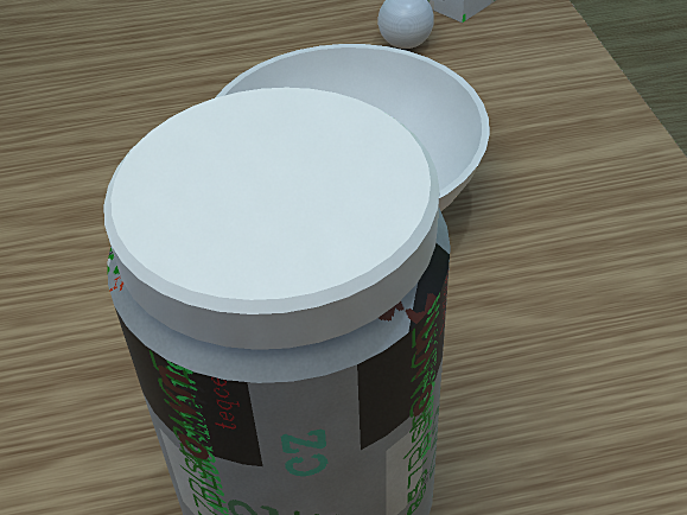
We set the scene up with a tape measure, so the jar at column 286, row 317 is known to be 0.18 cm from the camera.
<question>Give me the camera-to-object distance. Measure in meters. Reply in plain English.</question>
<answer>I think there's been a mix-up: it looks like 0.179 m, not 0.18 cm.</answer>
